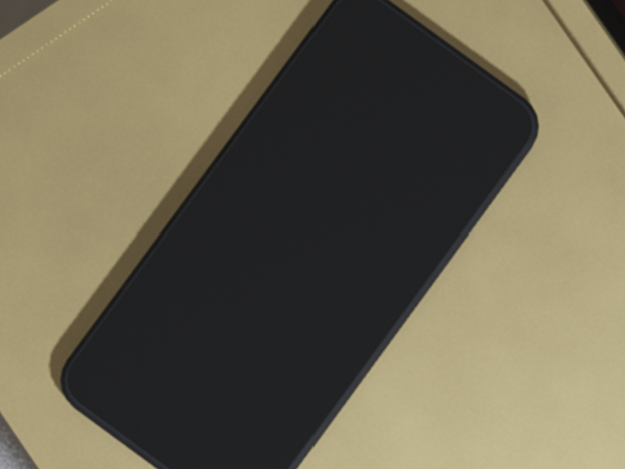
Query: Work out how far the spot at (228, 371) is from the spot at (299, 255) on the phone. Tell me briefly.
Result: My estimate is 0.04 m.
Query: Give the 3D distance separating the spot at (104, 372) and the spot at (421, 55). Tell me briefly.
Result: 0.13 m
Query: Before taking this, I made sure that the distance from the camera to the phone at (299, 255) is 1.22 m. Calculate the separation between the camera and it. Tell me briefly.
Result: The answer is 1.22 m.
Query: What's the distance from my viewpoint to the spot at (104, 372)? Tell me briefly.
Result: 1.22 m from the camera.
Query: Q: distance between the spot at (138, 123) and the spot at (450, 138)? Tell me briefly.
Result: It comes to 0.09 m.
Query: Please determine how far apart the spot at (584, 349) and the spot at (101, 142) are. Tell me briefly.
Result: It comes to 0.15 m.
